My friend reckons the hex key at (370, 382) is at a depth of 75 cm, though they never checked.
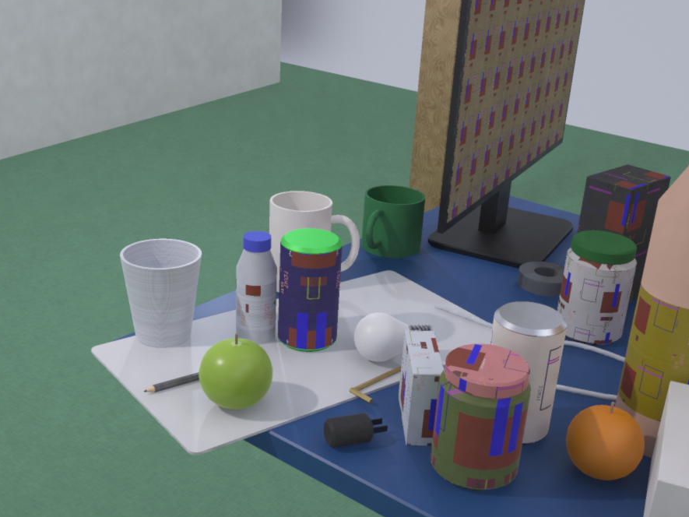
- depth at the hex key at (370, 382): 90.3 cm
